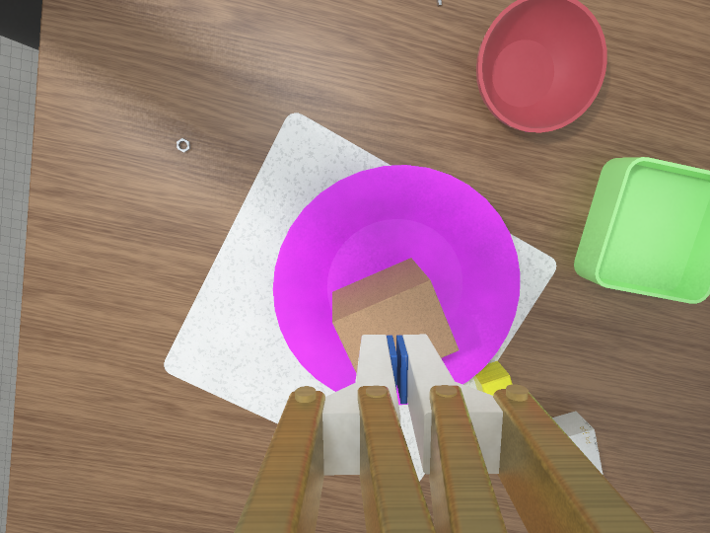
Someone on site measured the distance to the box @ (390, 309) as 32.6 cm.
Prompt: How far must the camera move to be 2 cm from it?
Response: 30.6 cm

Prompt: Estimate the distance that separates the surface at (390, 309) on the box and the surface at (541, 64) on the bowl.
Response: 23.9 cm

